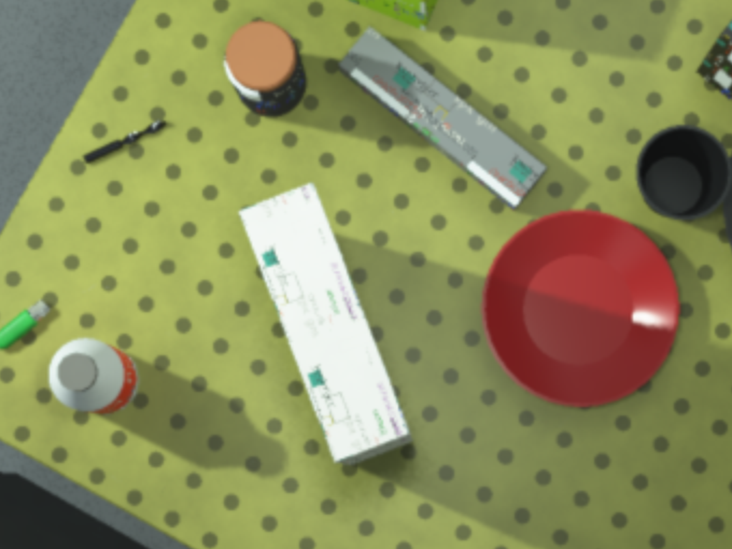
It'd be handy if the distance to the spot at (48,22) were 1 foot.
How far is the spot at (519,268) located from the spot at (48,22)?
They're about 3.3 feet apart.
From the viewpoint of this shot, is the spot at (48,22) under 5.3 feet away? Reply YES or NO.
NO.
